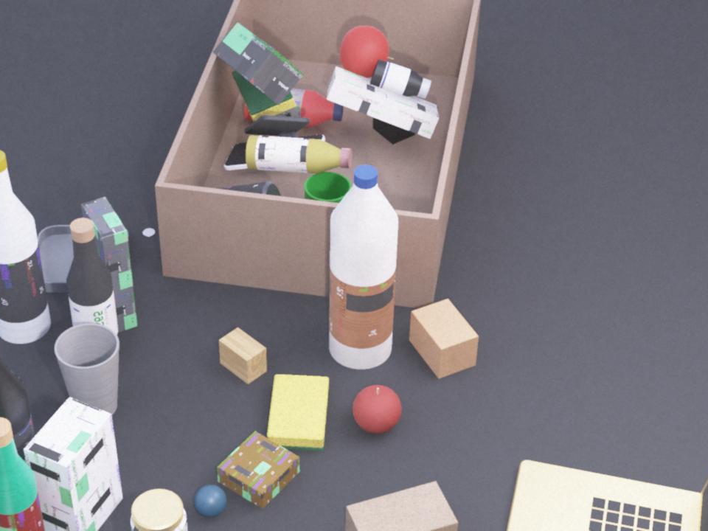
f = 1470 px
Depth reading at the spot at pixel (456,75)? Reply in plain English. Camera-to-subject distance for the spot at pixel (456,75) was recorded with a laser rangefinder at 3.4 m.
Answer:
Along the camera's viewing axis, the spot at pixel (456,75) is 3.4 m out.
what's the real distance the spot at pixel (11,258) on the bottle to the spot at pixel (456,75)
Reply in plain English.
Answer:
The direct distance between the spot at pixel (11,258) on the bottle and the spot at pixel (456,75) works out to 1.24 m.
